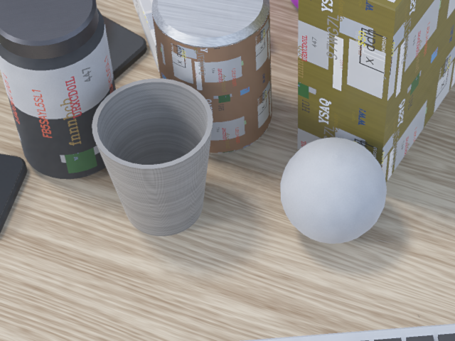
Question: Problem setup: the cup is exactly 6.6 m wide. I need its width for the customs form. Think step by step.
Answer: 6.6 m can't be right, so I'll go by the picture.
Distance ≈ 70.5 cm
Edges: (99, 150), (207, 162)
Apparent size = sqrt((207 - 99)^2 + (162 - 150)^2) = 109 px
Focal length ≈ 1180 px
Real size = distance * apparent size / focal length = 70.5 * 109 / 1180 = 6.5 cm
